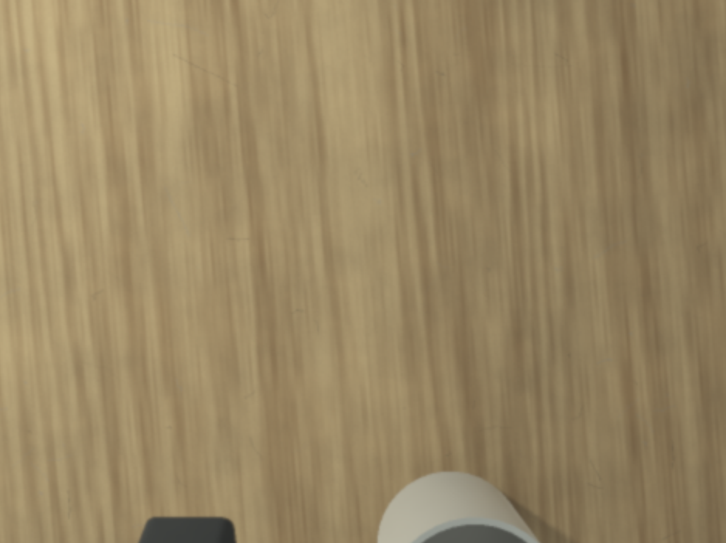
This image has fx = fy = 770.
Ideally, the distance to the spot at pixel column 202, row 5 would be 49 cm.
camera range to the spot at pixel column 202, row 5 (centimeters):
42.7
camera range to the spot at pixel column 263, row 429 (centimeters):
41.9
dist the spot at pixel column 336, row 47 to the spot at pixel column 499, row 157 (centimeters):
10.8
